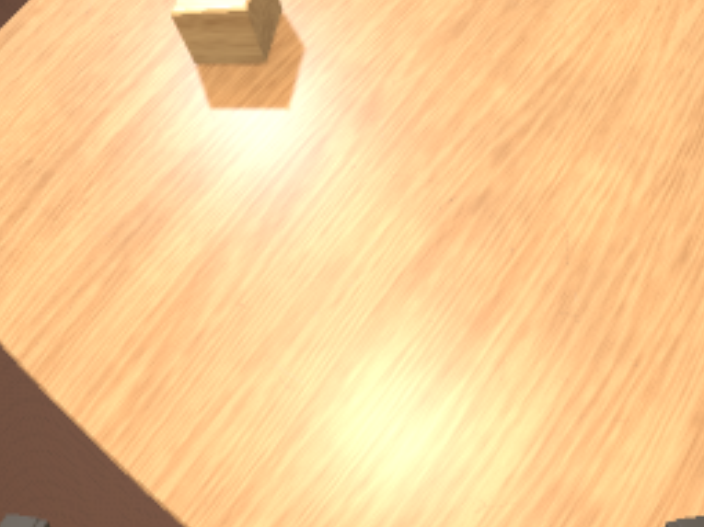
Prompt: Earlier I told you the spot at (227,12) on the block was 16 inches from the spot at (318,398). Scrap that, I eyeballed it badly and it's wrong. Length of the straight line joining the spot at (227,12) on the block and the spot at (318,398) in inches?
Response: 7.3 inches

